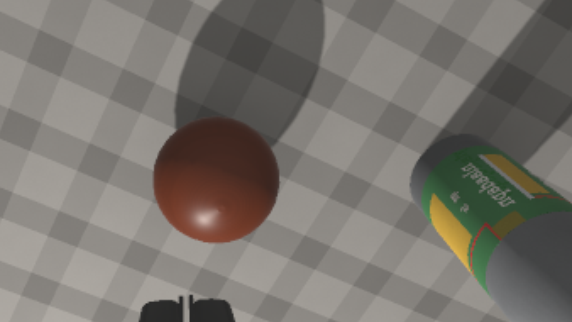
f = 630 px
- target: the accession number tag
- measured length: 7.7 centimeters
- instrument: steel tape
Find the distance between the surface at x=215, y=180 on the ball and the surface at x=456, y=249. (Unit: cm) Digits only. 10.2
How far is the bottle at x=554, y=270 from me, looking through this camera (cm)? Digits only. 21.1
